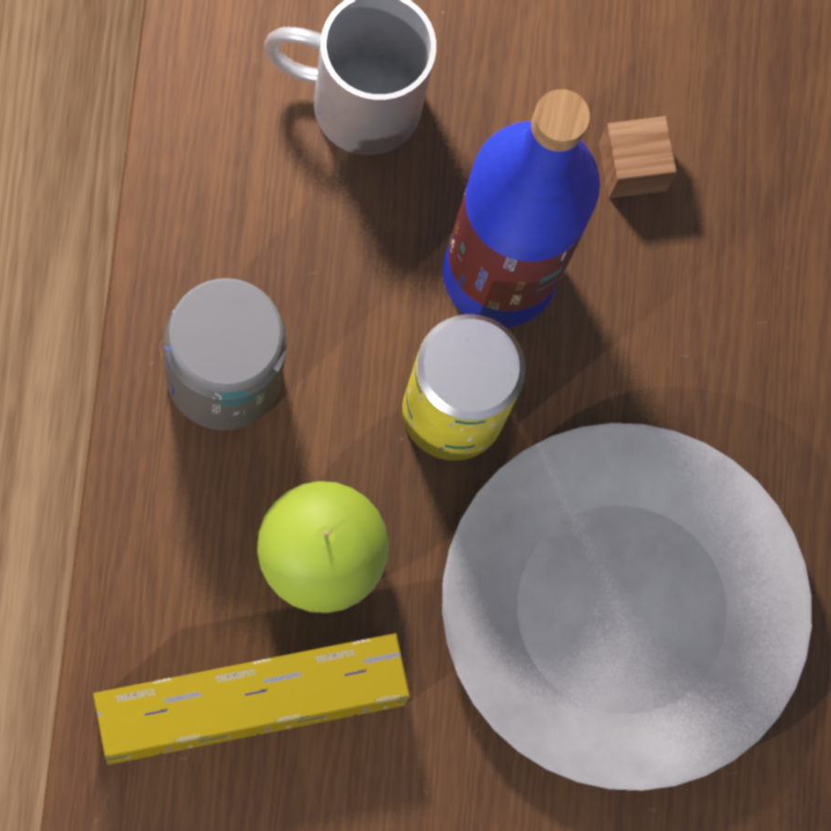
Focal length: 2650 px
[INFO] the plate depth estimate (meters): 1.7
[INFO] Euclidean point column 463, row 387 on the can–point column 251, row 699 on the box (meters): 0.2
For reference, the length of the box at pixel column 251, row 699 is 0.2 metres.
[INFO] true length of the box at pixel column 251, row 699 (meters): 0.2
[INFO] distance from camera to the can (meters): 1.7
